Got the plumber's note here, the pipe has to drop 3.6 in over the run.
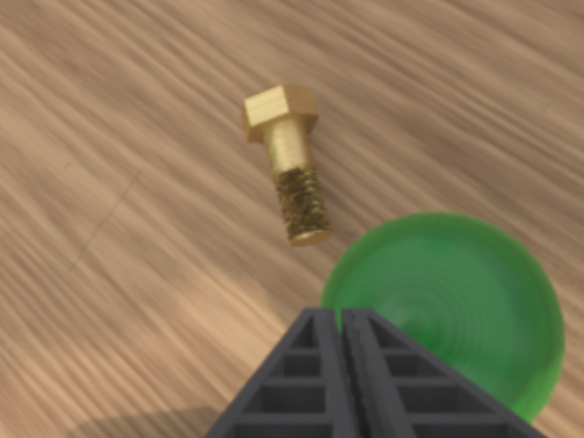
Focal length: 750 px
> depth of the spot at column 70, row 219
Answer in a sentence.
It's about 7.6 in away.
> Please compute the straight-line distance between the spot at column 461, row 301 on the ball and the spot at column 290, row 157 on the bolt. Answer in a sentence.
The distance is about 2.3 in.
